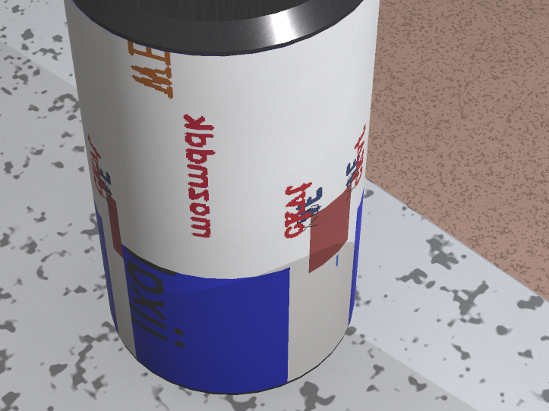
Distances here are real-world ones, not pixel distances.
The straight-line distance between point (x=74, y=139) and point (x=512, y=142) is 90.5 centimeters.
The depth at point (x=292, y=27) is 24 centimeters.
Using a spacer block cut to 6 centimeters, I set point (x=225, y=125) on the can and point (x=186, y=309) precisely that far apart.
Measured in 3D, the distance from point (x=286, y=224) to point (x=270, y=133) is 2.8 centimeters.
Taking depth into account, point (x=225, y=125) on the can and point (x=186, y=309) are 6 centimeters apart.
